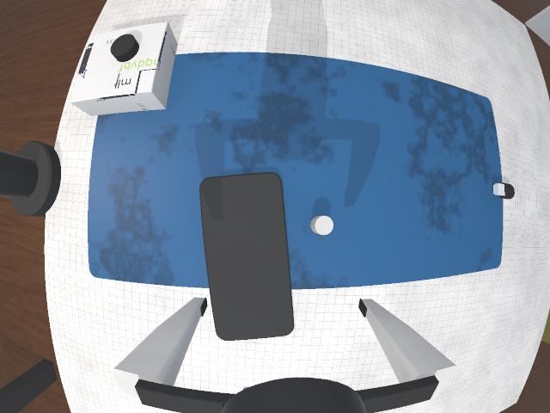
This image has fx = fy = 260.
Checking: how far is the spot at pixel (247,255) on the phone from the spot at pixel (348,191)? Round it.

12 cm

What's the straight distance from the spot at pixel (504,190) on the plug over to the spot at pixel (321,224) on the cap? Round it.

27 cm

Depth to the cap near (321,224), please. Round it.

23 cm

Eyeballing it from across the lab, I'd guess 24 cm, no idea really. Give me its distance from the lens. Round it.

23 cm

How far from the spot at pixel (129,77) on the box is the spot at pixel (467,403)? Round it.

64 cm

